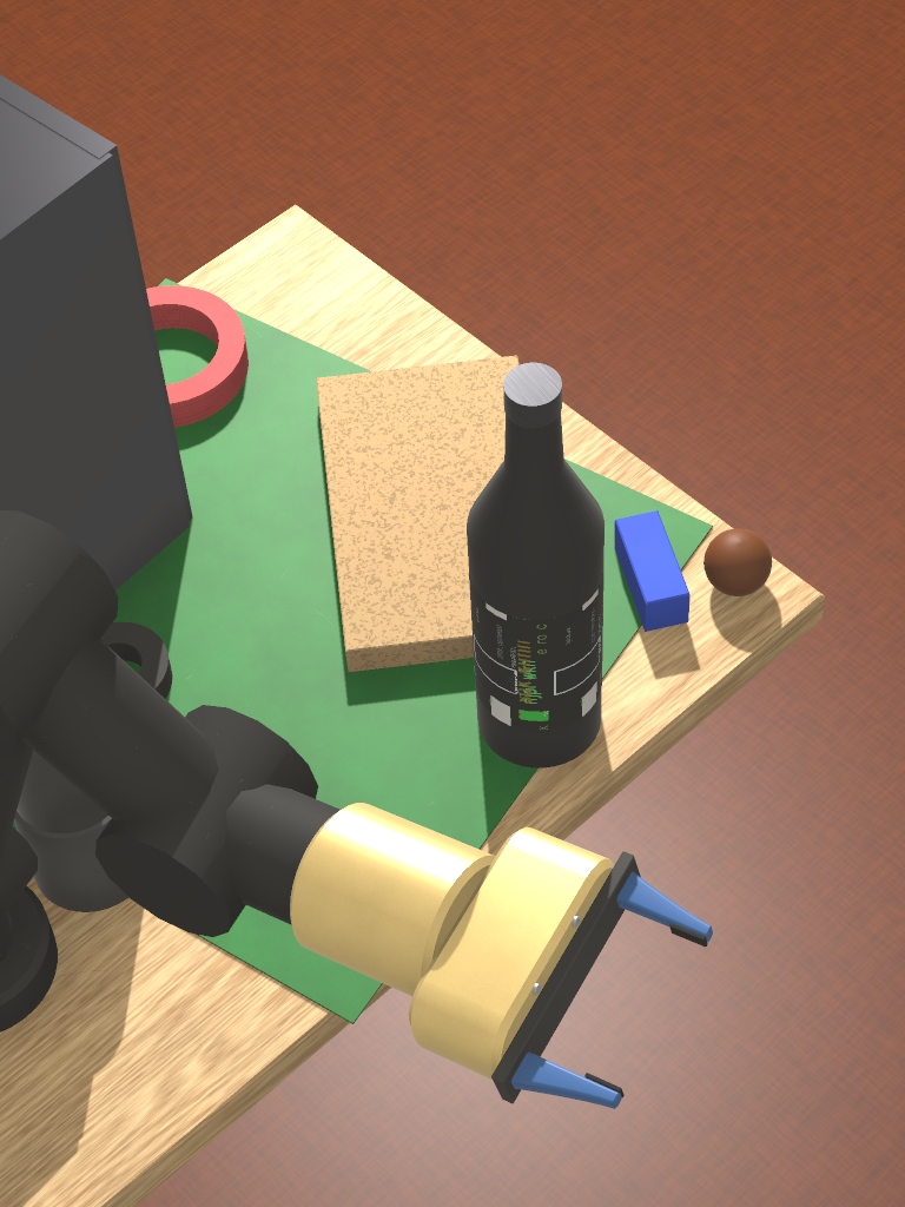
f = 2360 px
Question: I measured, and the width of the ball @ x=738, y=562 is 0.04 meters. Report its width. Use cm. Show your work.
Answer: Actual size ≈ 4.0 cm (as stated)
Answer: 4.0 cm
